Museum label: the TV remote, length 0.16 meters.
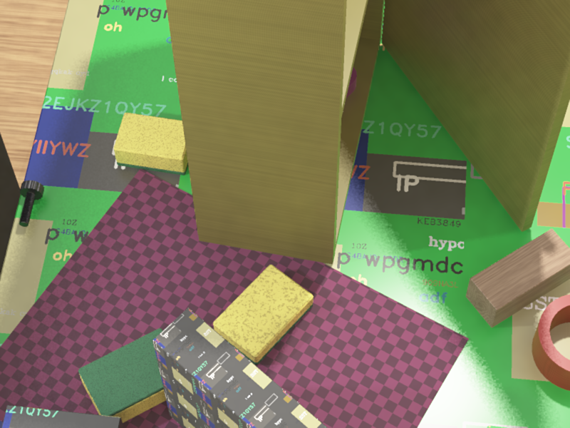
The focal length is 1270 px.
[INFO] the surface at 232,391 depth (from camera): 1.25 meters
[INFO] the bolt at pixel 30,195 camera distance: 1.58 meters
